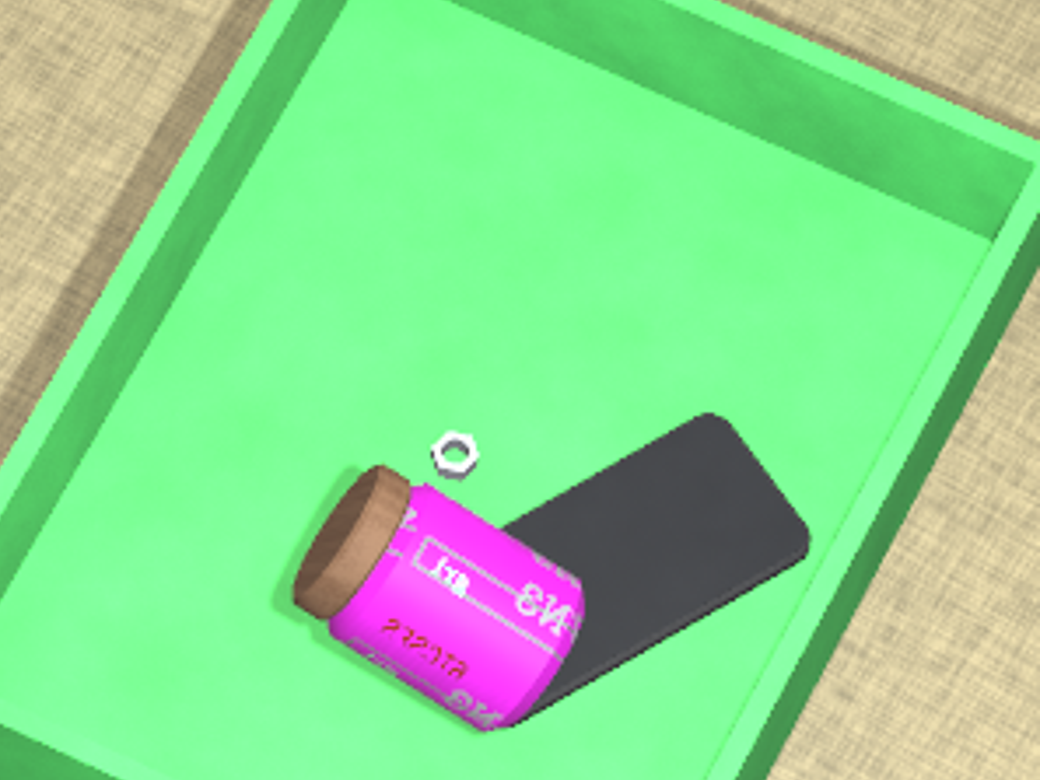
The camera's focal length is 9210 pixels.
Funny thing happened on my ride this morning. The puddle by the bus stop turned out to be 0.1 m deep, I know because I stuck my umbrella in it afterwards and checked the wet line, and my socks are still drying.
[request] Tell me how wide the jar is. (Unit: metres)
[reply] 0.07
